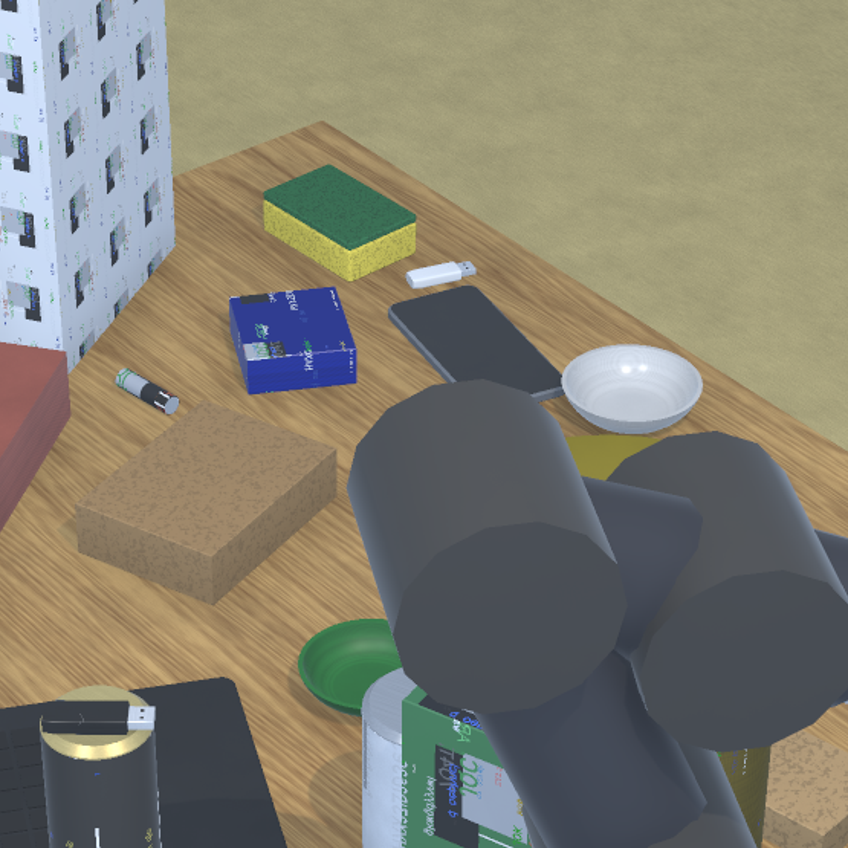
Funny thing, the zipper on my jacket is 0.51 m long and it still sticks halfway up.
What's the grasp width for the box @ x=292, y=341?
About 0.08 m.
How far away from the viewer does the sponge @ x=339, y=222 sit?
About 2.38 m.
